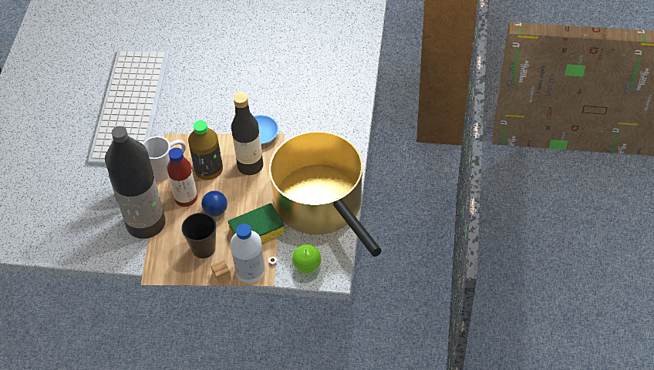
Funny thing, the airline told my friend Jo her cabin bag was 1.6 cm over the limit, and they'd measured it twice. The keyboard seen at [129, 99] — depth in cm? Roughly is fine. 253
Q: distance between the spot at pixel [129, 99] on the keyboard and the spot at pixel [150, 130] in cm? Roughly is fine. 11
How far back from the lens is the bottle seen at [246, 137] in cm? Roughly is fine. 230
